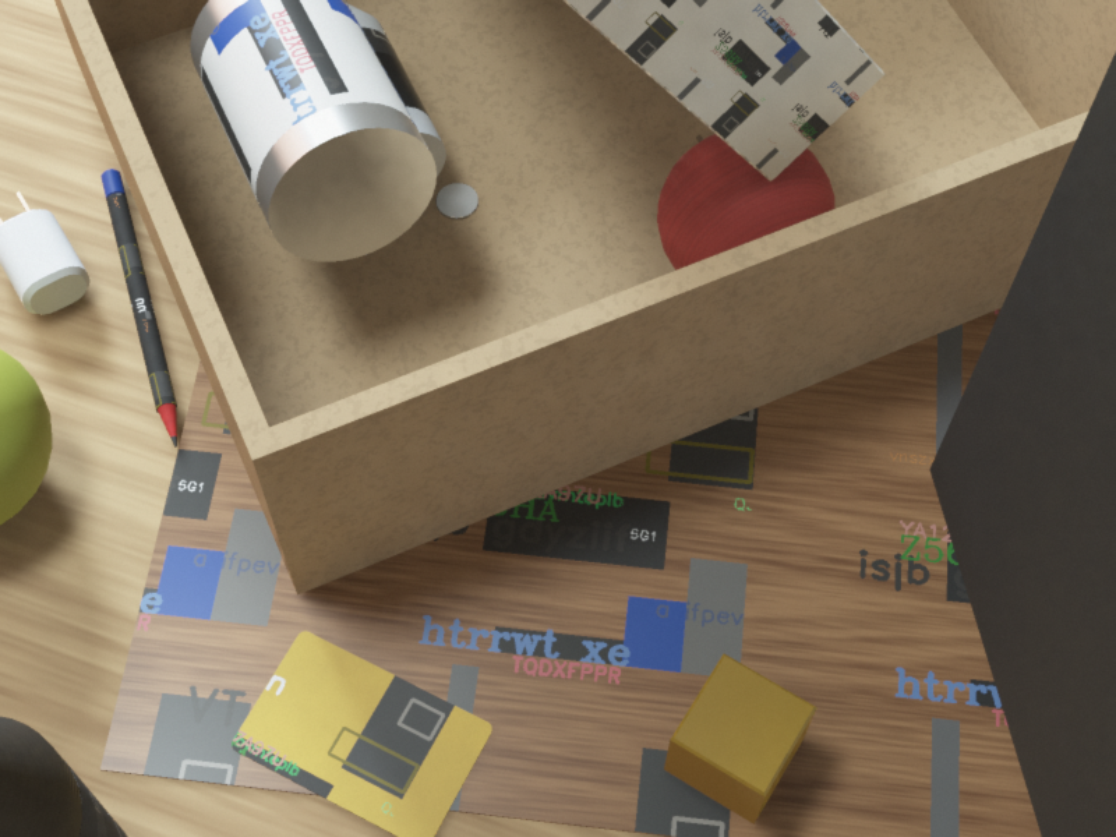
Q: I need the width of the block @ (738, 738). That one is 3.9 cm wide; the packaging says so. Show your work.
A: Physical size = 3.9 cm (given)
Answer: 3.9 cm
